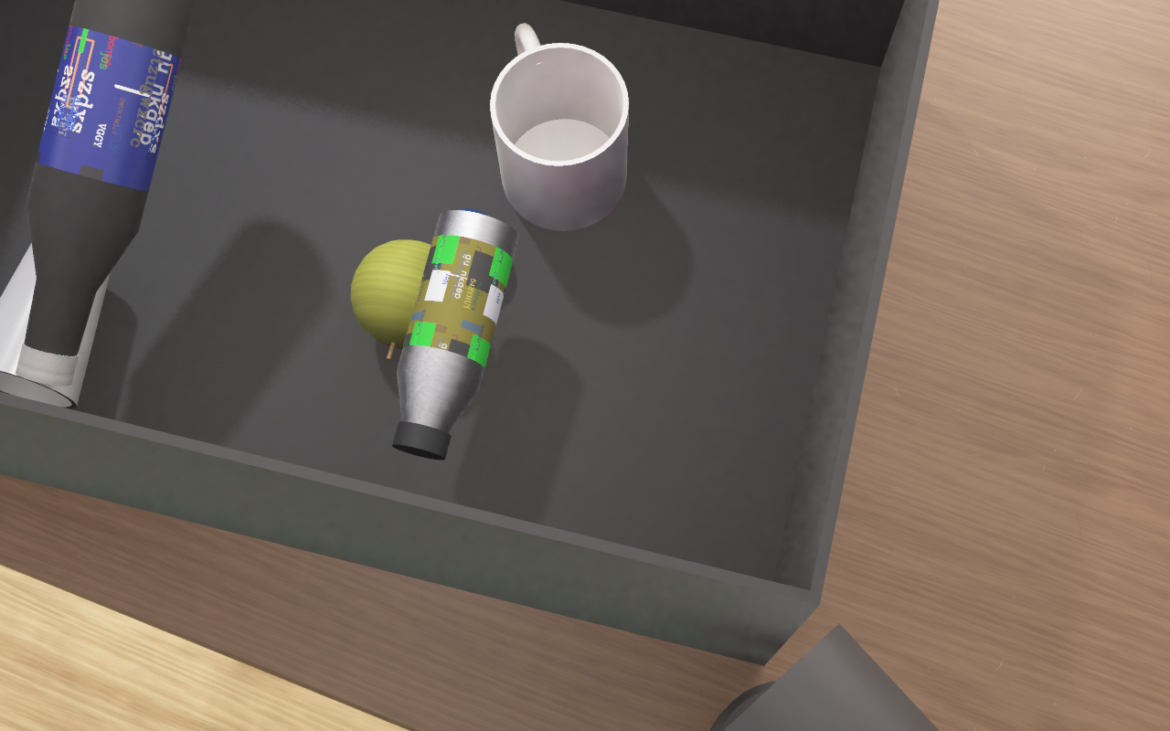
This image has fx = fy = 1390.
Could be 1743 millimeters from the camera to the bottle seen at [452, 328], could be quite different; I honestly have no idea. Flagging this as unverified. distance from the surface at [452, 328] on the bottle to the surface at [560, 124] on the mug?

About 204 millimeters, straight-line.

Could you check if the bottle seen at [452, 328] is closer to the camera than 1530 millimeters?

Yep.

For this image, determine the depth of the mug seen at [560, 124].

Roughly 891 millimeters from the viewpoint.

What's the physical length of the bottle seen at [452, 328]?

Probably 137 millimeters.

